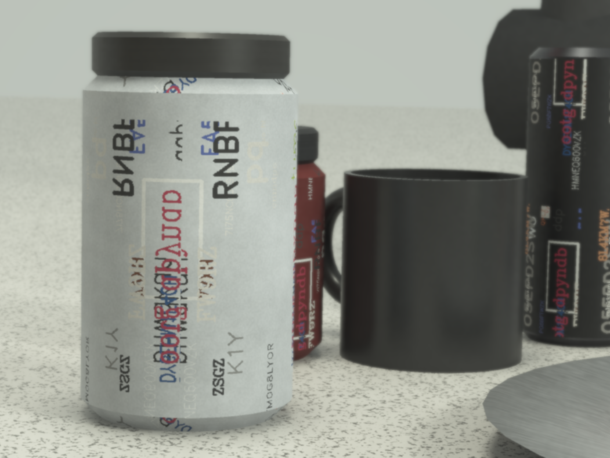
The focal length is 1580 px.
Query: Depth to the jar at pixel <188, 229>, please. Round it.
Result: about 0.52 m
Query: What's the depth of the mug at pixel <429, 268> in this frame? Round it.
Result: about 0.64 m
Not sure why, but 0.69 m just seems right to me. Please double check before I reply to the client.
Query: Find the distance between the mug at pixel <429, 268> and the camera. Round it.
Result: about 0.64 m
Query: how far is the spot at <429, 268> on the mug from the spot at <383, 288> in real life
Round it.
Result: about 0.02 m
